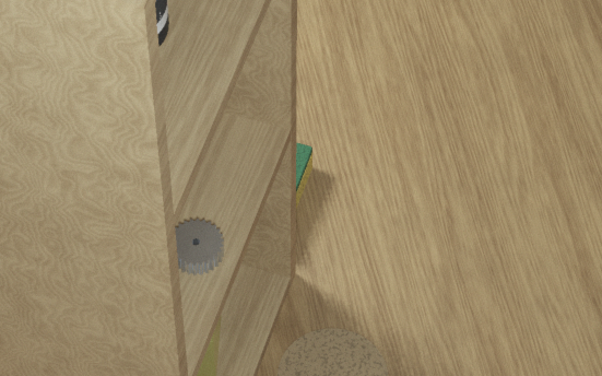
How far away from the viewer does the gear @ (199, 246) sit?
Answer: 153.9 centimeters
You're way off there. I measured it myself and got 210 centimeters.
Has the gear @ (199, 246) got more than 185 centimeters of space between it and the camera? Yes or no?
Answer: yes
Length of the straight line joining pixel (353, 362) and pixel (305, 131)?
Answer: 36.2 centimeters
